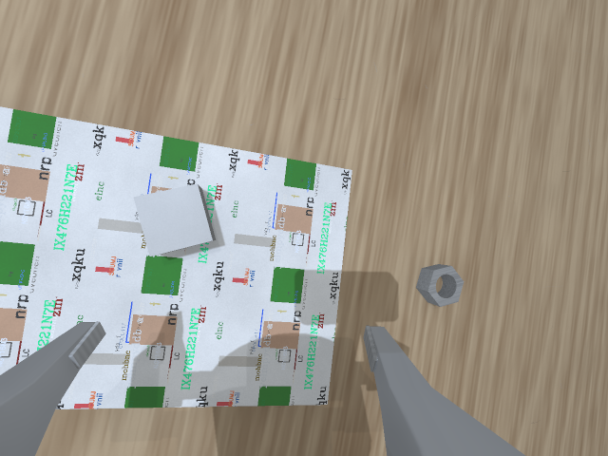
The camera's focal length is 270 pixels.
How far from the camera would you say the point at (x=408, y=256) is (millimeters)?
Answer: 196 millimeters
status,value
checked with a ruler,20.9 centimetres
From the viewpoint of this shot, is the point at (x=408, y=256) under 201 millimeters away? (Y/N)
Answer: N
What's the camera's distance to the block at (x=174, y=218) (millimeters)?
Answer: 148 millimeters
